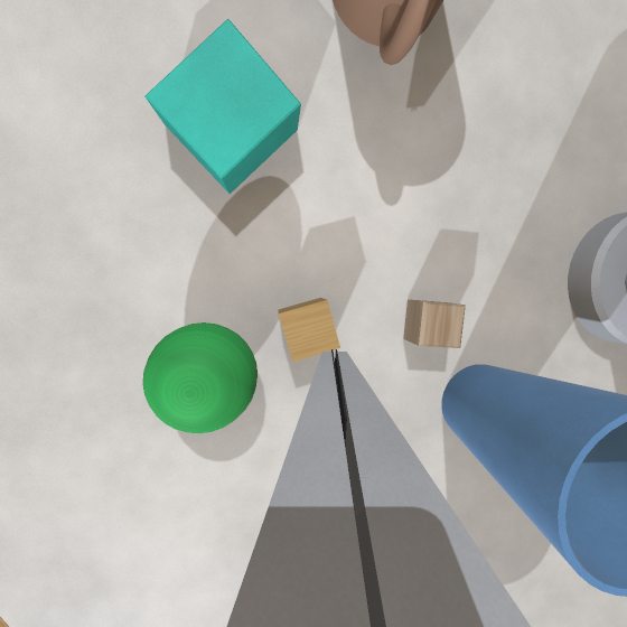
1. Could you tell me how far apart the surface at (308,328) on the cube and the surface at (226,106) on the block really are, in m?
about 0.117 m
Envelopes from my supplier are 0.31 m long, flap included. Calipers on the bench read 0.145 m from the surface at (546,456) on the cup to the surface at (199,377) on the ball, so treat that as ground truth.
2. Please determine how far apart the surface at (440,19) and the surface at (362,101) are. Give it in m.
about 0.069 m
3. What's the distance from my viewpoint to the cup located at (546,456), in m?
about 0.129 m
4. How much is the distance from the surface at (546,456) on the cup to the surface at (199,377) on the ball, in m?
0.145 m
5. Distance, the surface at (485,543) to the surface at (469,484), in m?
about 0.048 m
